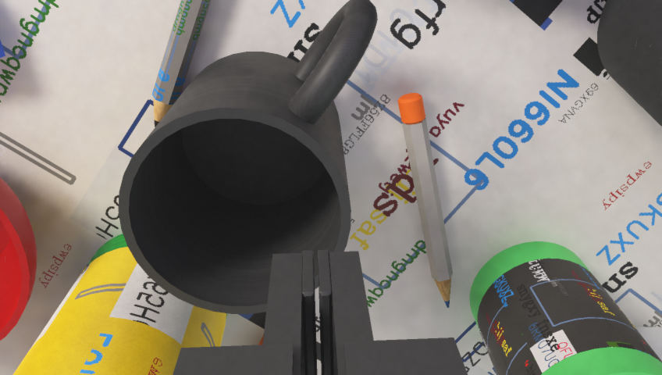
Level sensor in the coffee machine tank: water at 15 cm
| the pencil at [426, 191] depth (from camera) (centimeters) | 24 |
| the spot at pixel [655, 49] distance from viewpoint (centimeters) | 17 |
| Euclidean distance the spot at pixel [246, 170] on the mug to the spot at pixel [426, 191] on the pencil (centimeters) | 8 |
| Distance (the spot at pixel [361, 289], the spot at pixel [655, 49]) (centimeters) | 14 |
